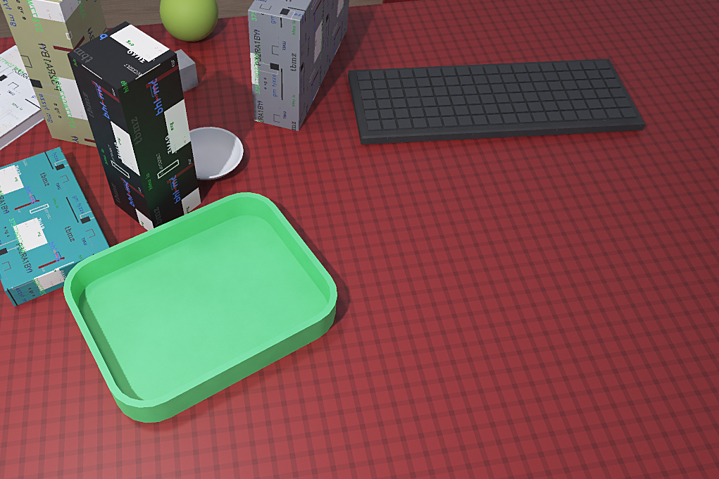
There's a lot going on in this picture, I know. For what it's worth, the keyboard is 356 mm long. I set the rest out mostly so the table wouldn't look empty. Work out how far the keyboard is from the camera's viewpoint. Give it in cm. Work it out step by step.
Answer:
Physical size = 35.6 cm, as given
Opposite edges: (353, 107), (628, 93)
Apparent size = sqrt((628 - 353)**2 + (107 - 93)**2) = 275 px
Focal length ~ 670 px
Depth = focal length * physical size / apparent size = 670 * 35.6 / 275 = 86.7 cm
